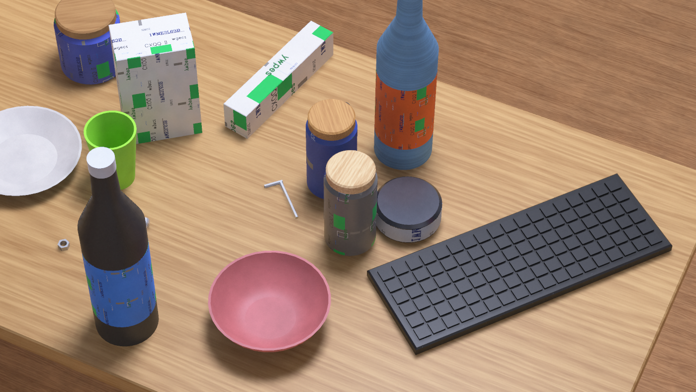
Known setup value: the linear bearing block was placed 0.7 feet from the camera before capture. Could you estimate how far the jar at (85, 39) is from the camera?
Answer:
7.3 feet
